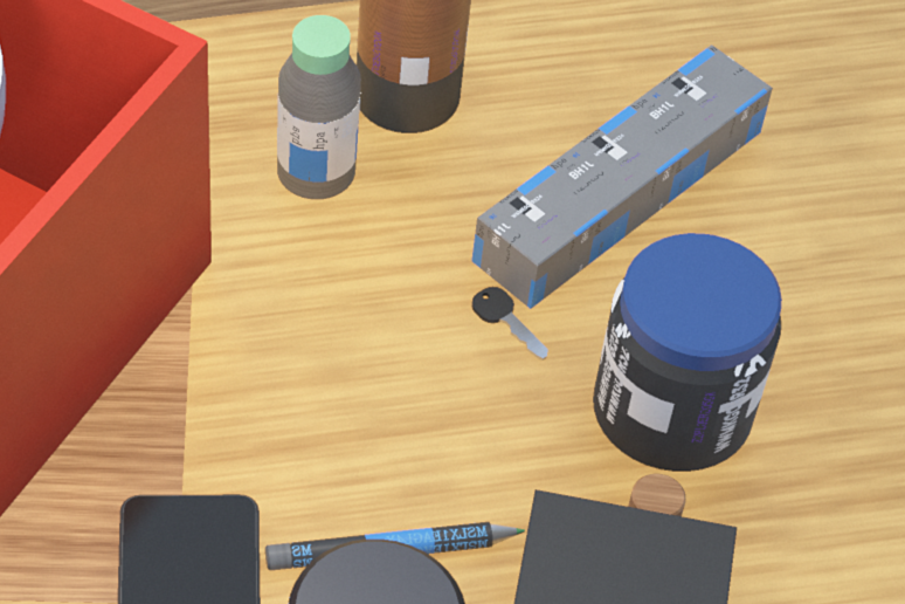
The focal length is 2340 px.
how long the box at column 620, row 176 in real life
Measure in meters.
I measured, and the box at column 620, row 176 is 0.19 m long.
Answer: 0.19
